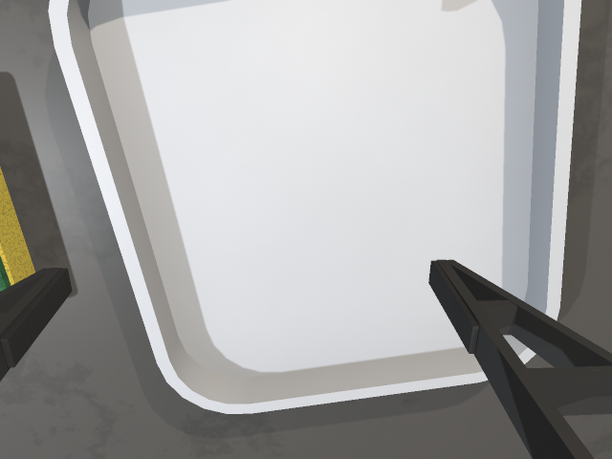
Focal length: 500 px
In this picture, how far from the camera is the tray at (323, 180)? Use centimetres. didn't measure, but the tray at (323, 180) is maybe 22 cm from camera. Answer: 25cm
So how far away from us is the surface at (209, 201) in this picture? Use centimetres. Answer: 25.3cm
